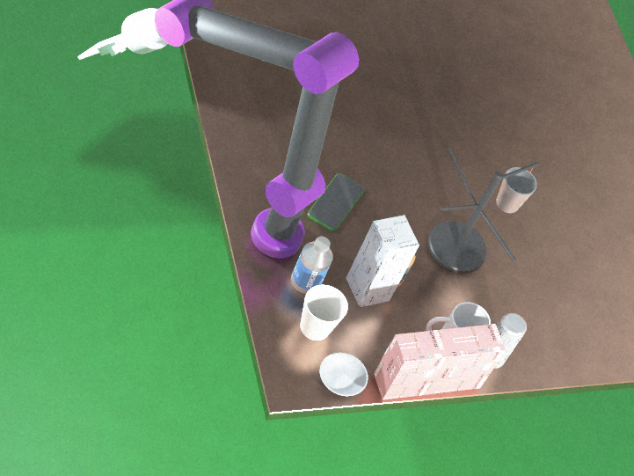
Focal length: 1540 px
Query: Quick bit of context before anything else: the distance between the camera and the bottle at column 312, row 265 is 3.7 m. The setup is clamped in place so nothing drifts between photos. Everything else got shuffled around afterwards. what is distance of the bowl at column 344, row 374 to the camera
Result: about 3.68 m
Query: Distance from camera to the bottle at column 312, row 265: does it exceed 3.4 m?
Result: yes
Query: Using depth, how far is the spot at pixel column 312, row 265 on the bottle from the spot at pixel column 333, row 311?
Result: about 0.13 m
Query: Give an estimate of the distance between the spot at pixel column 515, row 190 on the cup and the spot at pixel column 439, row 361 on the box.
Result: about 0.54 m
